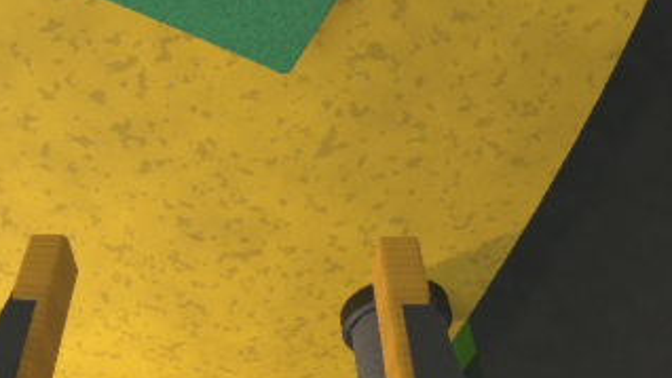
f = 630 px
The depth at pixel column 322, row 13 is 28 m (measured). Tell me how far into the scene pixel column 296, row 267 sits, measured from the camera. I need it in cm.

Roughly 46.1 cm

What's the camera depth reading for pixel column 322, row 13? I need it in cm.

Roughly 28.4 cm. The 28 m figure must have the wrong number or unit.

